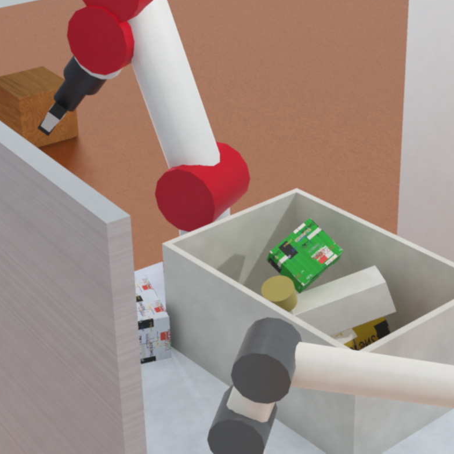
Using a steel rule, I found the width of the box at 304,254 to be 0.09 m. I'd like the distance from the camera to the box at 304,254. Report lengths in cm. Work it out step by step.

Actual size ≈ 9.0 cm (your figure)
Edge pixels: (281, 275), (327, 235)
Size in the image = √((327 − 281)² + (275 − 235)²) = 61 px
Focal length ≈ 1140 px
Depth = focal length × actual size / size in the image = 1140 × 9.0 / 61 = 168.2 cm
